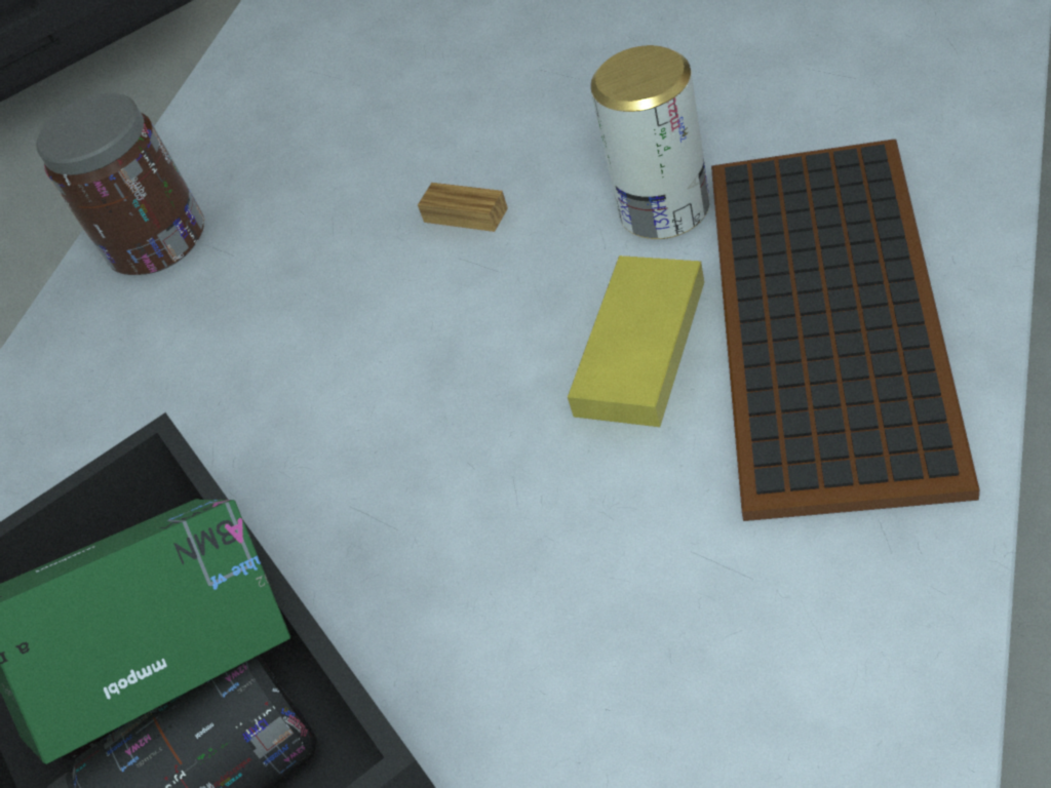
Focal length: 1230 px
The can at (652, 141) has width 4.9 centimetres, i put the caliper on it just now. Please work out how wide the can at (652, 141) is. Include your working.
Actual size = 4.9 cm (given)
Answer: 4.9 cm
